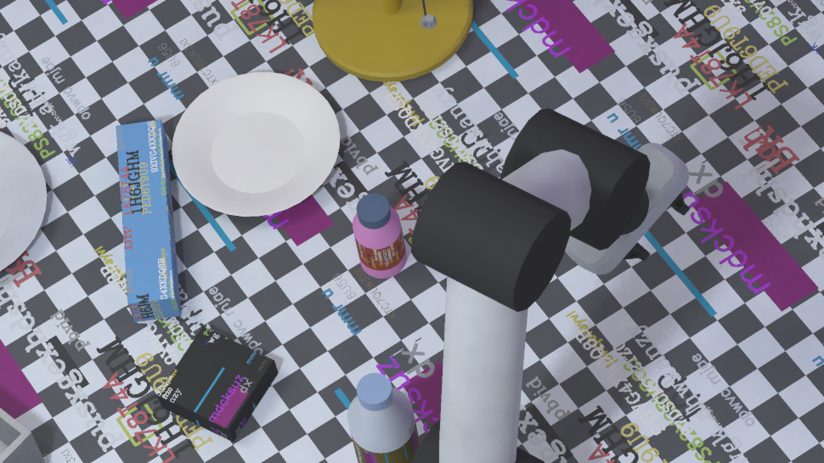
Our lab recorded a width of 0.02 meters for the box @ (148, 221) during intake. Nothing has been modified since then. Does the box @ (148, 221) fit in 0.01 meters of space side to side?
Nope
